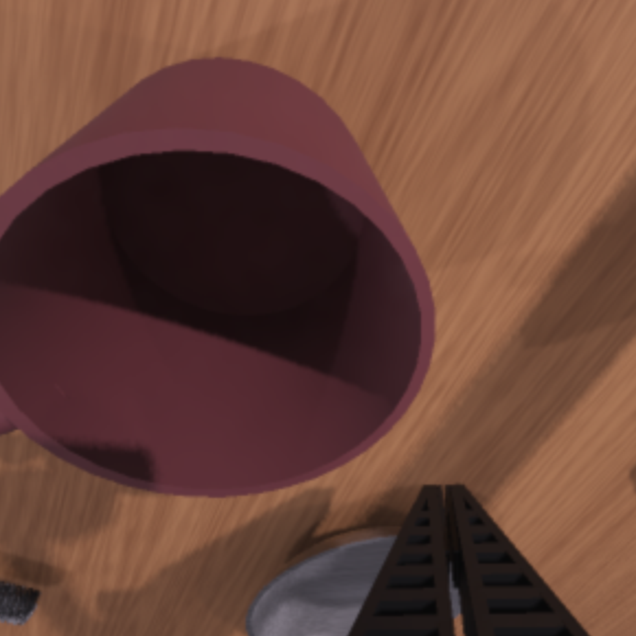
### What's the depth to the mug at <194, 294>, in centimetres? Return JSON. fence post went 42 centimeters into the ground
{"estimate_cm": 17.7}

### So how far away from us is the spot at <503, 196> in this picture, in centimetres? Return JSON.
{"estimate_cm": 16.7}

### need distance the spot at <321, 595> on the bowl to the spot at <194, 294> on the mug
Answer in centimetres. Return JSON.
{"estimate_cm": 21.7}

